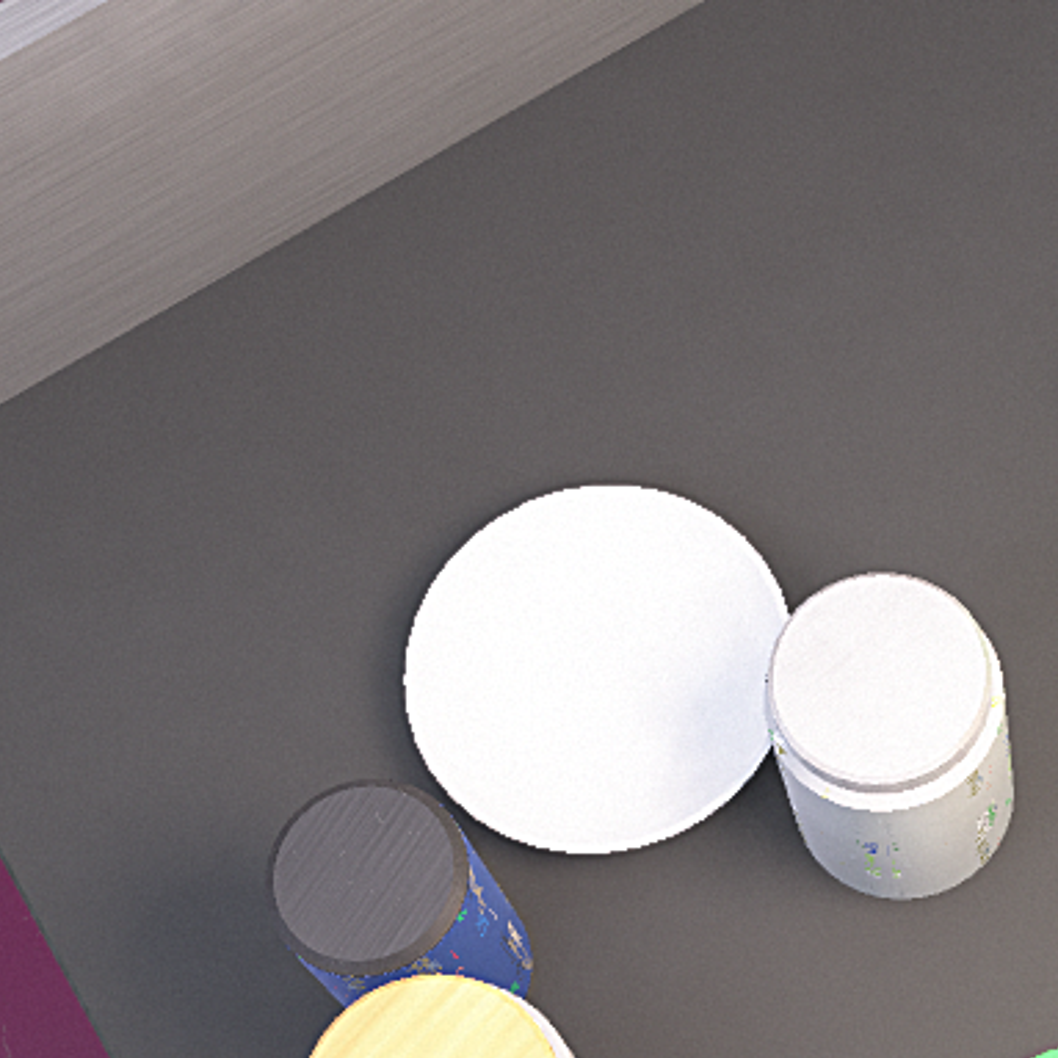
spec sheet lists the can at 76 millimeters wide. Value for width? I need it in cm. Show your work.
True size = 7.6 cm (as stated)
No estimate is needed, so the answer is 7.6 cm.
